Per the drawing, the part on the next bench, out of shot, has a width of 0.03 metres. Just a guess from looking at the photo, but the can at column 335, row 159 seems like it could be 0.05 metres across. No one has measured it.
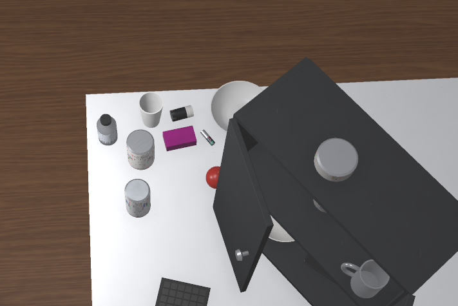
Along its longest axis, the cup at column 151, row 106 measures 0.1 metres.
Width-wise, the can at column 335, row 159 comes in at 0.08 metres.
